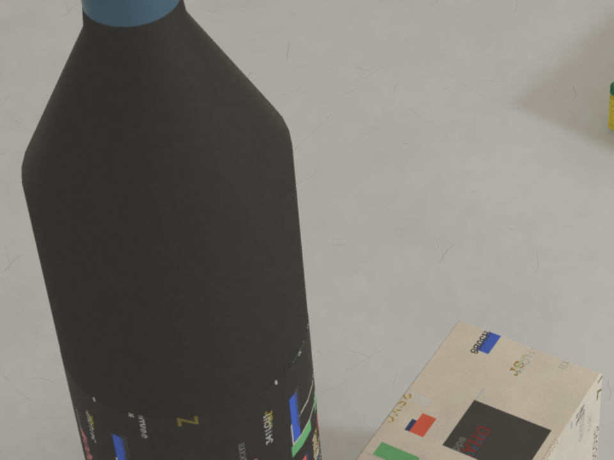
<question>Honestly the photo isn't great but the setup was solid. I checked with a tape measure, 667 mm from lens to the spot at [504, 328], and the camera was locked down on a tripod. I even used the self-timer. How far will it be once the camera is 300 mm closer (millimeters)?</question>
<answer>367</answer>
